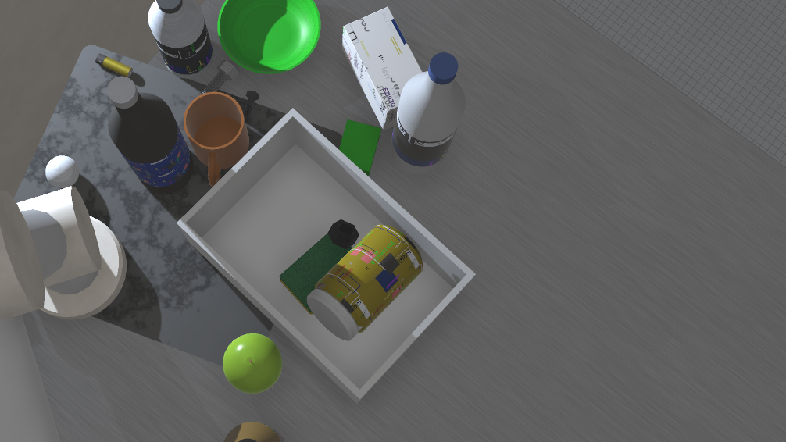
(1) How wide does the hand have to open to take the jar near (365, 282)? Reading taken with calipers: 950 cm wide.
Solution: I think there's been a mix-up: it looks like 8 cm, not 950 cm.
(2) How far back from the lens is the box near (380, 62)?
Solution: 131 cm
